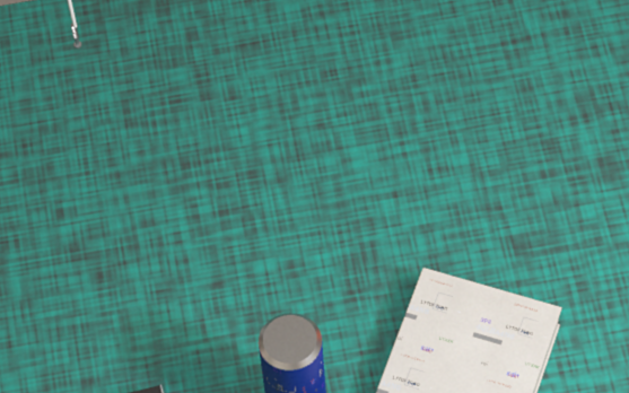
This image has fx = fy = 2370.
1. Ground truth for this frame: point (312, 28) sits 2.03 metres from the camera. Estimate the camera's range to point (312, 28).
2.03 metres.
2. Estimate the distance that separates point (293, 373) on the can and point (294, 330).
0.03 metres.
